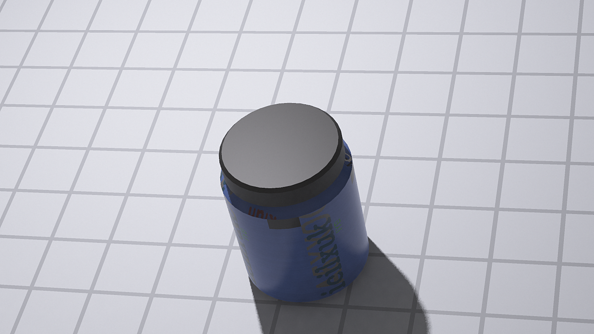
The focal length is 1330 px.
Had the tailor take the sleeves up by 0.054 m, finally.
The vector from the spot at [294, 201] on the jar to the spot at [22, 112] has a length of 0.3 m.
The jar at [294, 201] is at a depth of 0.715 m.
